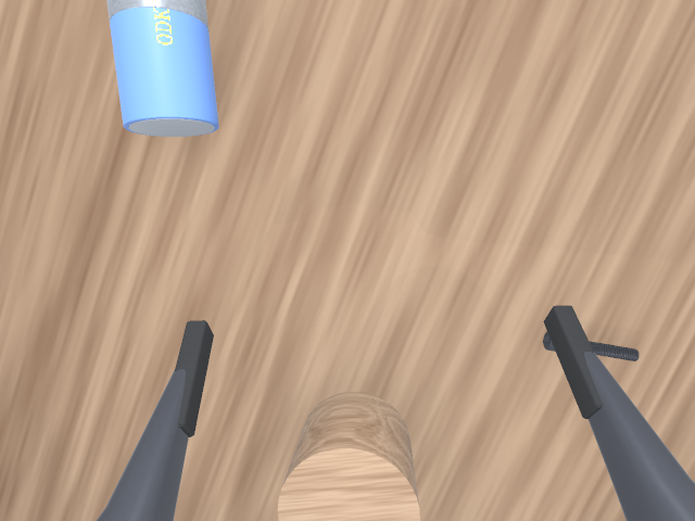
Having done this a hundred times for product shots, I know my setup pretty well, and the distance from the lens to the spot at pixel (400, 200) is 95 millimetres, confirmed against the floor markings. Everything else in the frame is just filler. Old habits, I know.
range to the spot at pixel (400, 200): 95 millimetres
